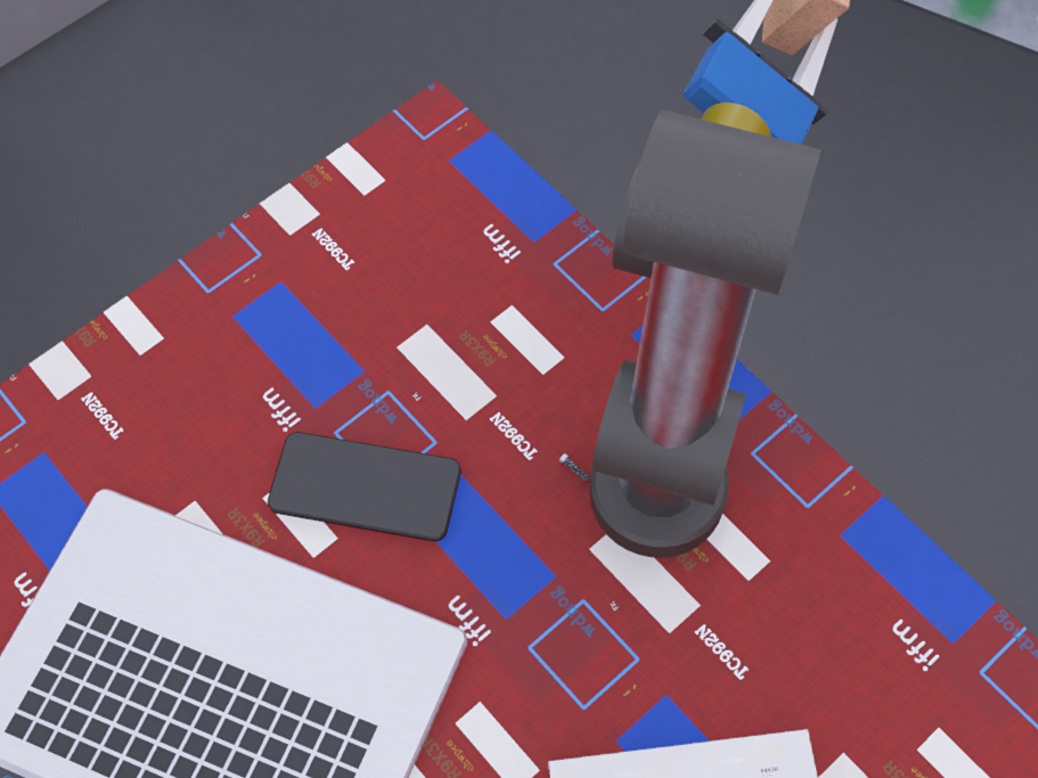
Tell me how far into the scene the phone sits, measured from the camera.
Approximately 103.5 cm
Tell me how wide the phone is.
Approximately 7.2 cm
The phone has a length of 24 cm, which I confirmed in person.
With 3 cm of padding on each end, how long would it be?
30 cm
